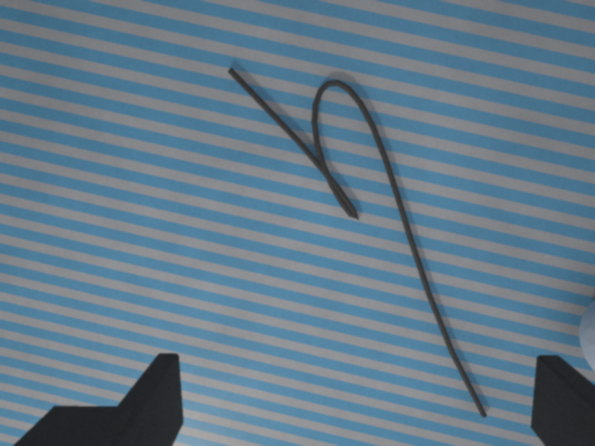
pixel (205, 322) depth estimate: 23.2 cm
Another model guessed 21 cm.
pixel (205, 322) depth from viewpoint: 23.2 cm
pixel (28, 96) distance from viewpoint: 21.7 cm
